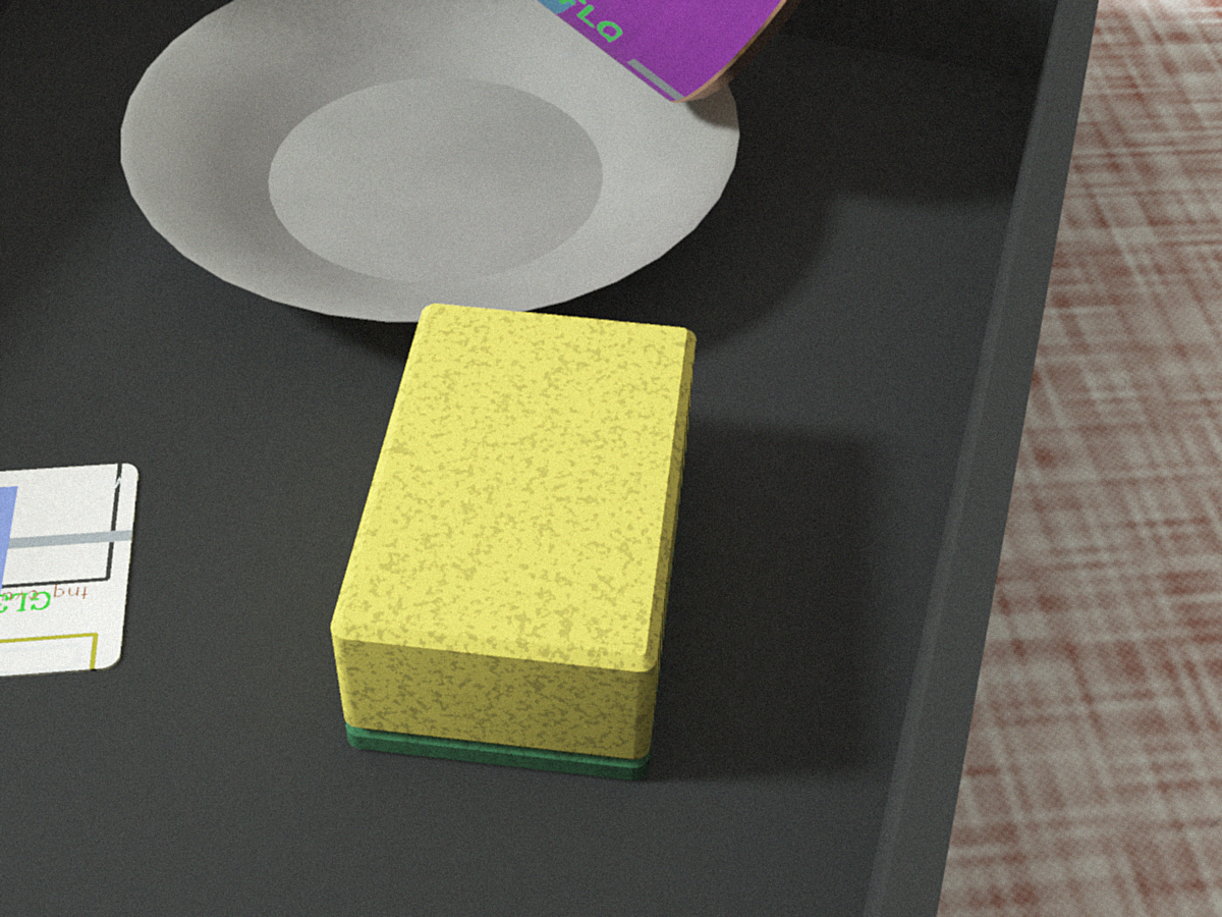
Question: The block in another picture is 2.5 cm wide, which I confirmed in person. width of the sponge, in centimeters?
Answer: I'd estimate 5.7 cm.

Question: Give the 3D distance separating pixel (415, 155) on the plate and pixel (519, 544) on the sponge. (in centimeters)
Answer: approx 16.4 cm

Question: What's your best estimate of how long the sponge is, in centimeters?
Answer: It measures roughly 9.2 cm.

